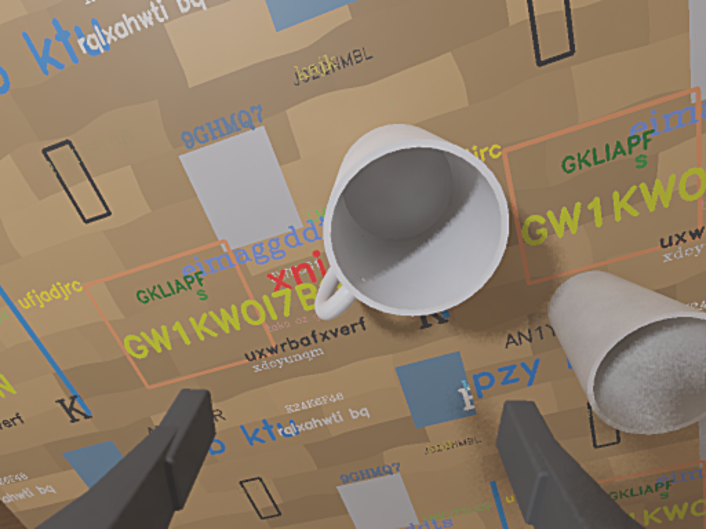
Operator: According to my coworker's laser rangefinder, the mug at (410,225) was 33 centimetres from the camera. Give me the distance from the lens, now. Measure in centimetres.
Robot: 33 centimetres
